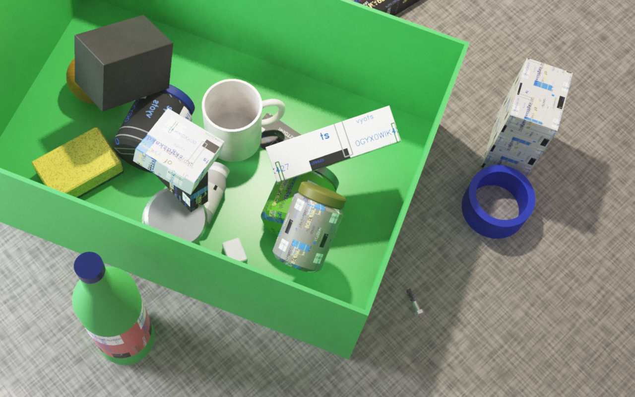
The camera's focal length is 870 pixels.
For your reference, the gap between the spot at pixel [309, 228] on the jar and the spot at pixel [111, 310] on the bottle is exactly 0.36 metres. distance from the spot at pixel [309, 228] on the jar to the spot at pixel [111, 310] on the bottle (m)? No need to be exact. 0.36 metres.
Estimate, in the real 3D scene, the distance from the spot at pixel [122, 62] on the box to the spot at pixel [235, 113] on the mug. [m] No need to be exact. Approx. 0.31 metres.
